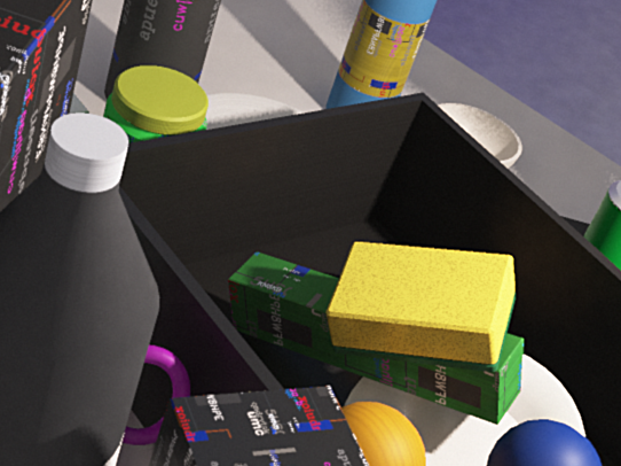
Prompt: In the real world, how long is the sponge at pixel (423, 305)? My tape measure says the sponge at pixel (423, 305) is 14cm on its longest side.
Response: 14cm

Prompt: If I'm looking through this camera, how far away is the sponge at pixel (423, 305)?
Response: around 100.9cm

